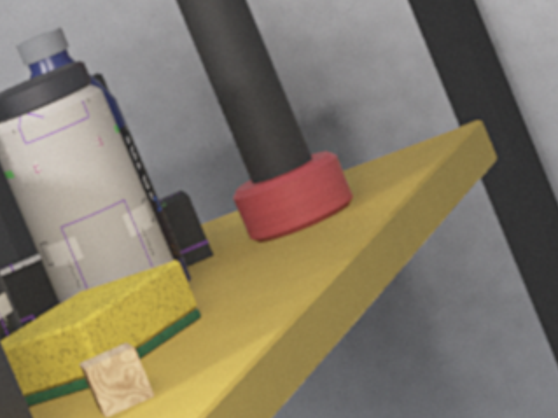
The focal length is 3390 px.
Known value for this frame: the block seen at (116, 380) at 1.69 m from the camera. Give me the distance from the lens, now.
1.69 m

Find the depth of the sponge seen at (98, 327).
About 1.81 m

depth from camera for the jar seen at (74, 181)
About 1.93 m

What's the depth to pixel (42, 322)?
About 1.86 m

